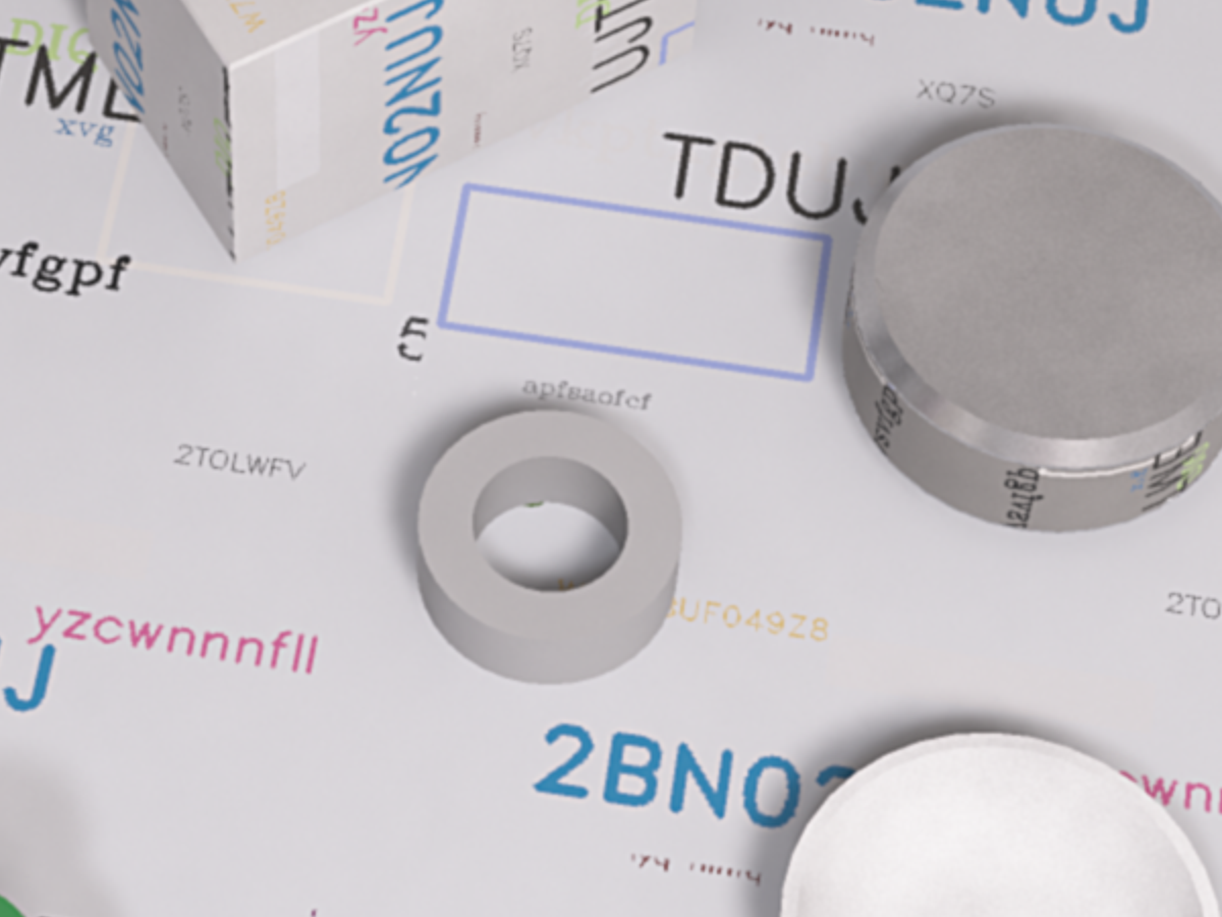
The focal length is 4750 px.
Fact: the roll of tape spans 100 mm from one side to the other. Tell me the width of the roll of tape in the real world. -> The roll of tape has a width of 100 mm.
